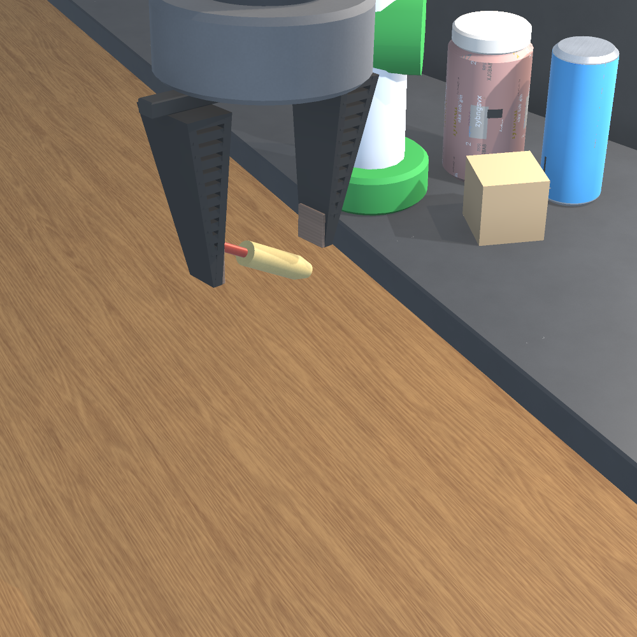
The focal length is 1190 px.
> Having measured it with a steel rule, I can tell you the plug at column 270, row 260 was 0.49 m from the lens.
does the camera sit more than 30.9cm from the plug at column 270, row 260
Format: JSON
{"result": true}
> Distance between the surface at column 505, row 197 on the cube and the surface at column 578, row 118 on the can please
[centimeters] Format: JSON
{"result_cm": 9.5}
